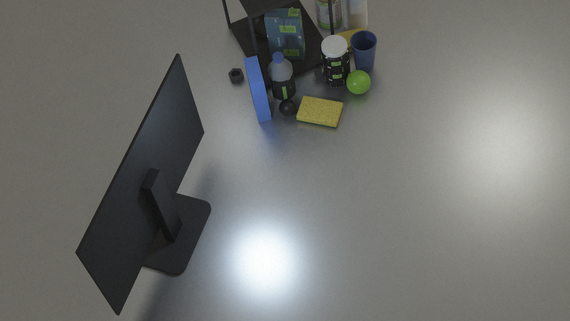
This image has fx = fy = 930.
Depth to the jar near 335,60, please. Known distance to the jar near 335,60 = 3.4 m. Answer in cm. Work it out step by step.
Depth = 340.0 cm (as stated)
No estimate is needed, so the answer is 340.0 cm.
